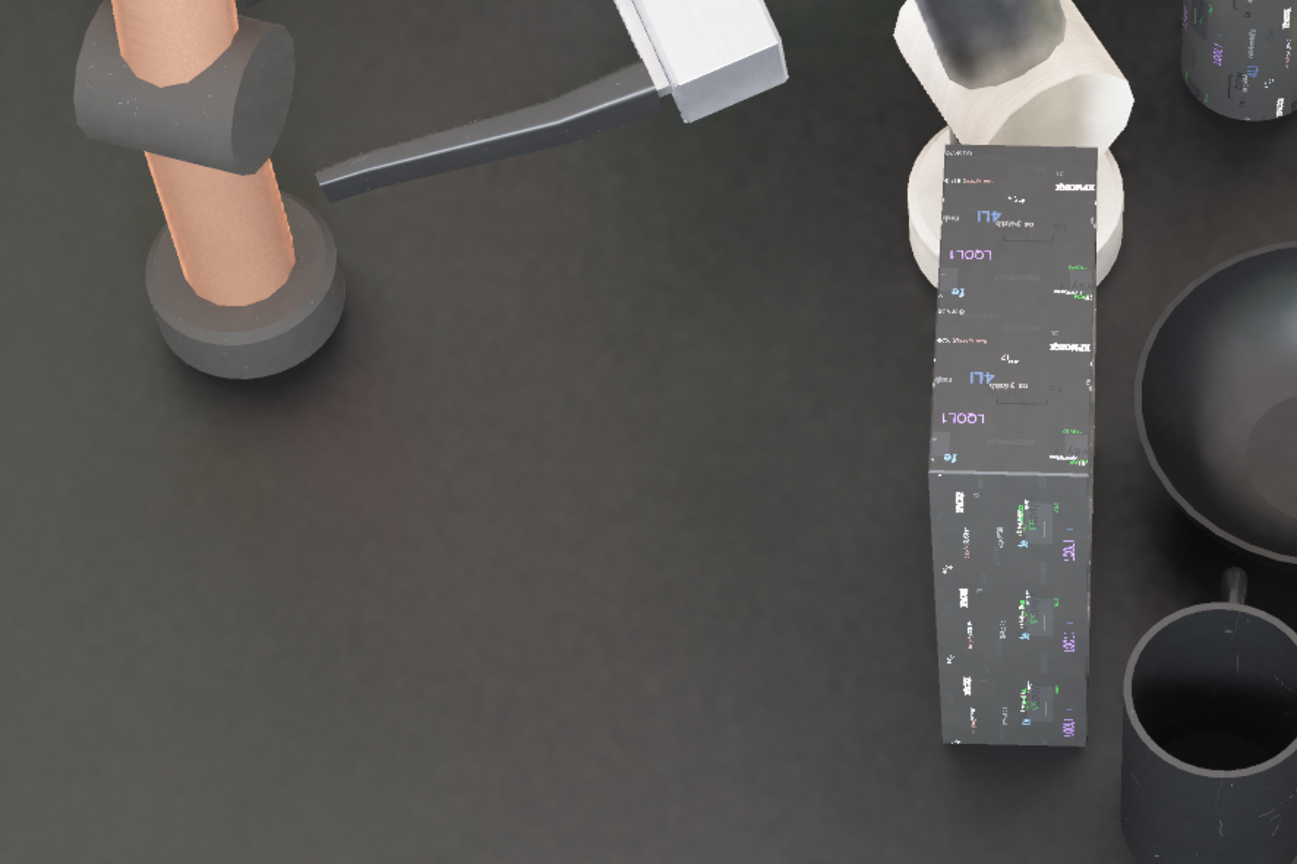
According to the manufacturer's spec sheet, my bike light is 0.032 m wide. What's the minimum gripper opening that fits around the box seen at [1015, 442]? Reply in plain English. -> Measured across, the box seen at [1015, 442] comes to 0.06 m.
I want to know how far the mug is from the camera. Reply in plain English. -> Measured from the camera, the mug is 1.68 m away.
